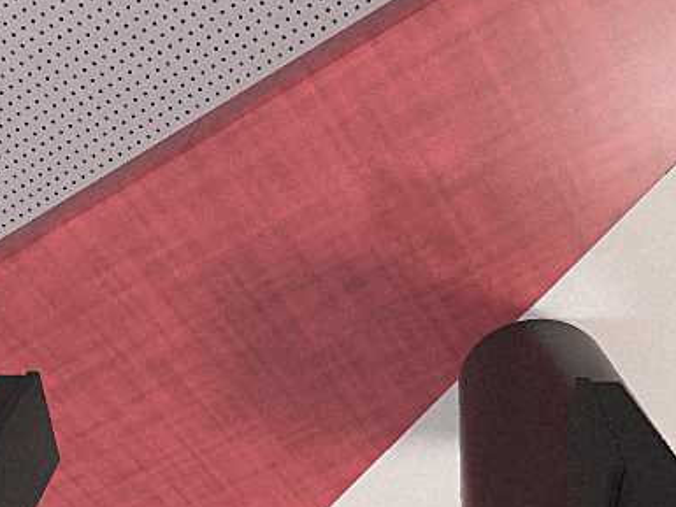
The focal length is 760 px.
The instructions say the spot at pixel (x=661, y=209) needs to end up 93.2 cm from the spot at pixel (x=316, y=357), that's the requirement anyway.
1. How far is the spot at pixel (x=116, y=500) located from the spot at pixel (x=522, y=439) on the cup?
15.5 cm.
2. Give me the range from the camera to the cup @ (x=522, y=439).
17.9 cm.
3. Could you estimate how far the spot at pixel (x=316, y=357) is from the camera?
23.7 cm.
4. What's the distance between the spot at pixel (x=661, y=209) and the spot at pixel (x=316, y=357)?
10.9 cm.
